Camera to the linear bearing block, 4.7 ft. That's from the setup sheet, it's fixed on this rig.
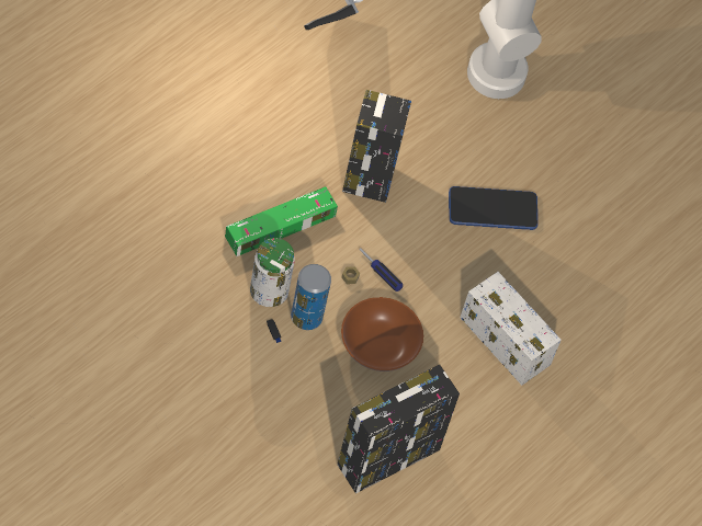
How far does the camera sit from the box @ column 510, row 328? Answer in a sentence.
The camera is 12.3 ft from the box @ column 510, row 328.
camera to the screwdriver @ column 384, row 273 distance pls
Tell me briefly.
About 12.6 ft.
